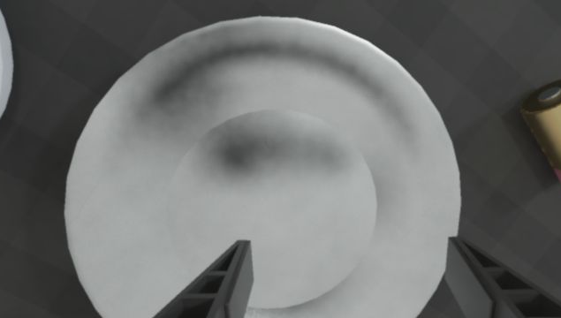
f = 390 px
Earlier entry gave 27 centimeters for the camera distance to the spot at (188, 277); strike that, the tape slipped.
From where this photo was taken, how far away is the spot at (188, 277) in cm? 22.6 centimeters
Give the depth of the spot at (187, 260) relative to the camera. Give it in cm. 22.4 centimeters
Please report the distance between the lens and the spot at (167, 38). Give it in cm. 20.4 centimeters
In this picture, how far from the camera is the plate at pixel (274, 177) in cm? 21.8 centimeters
